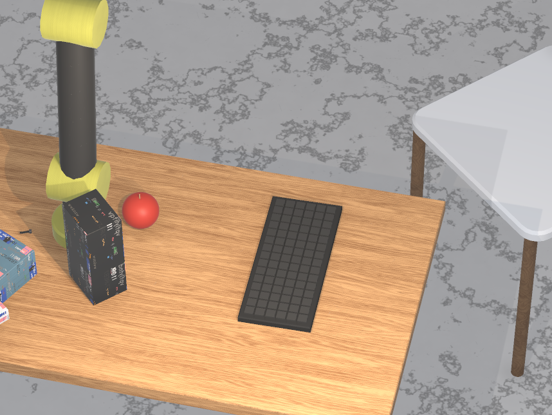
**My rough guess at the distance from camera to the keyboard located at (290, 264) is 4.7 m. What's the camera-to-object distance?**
~4.2 m

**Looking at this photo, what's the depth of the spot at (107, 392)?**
~5.08 m

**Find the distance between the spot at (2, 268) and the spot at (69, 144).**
~0.25 m

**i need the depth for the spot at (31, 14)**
~5.92 m

